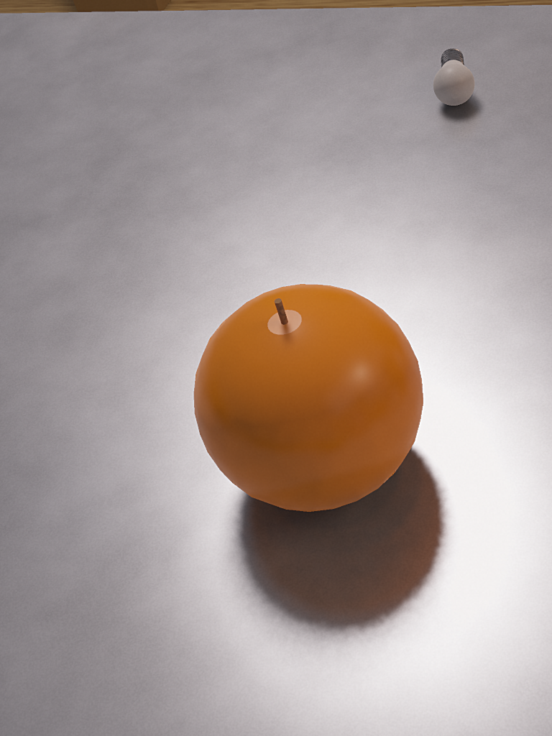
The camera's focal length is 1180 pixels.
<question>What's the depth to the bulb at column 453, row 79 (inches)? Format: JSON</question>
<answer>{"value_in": 23.3}</answer>
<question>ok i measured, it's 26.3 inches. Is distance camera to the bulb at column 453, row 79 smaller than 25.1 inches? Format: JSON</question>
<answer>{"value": false}</answer>
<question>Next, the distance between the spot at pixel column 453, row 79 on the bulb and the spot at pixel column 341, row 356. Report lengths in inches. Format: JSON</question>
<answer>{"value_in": 11}</answer>
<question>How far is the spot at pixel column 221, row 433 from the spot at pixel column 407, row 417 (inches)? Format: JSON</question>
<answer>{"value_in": 2.9}</answer>
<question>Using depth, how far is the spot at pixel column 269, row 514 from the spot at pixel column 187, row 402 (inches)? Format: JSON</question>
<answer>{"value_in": 3.4}</answer>
